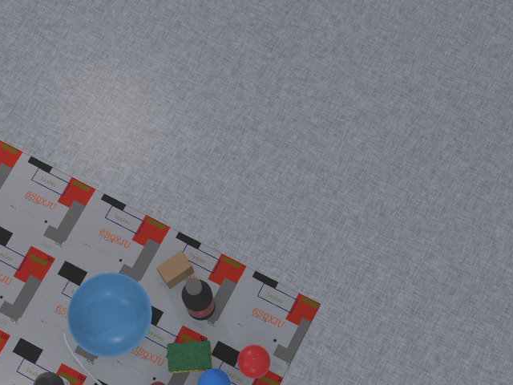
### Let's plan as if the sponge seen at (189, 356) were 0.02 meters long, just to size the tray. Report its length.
Approx. 0.09 meters.

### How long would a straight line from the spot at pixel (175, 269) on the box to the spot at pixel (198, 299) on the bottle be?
Approx. 0.14 meters.

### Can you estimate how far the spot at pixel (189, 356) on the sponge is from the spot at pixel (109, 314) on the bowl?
Approx. 0.2 meters.

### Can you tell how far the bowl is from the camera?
Approx. 2.18 meters.

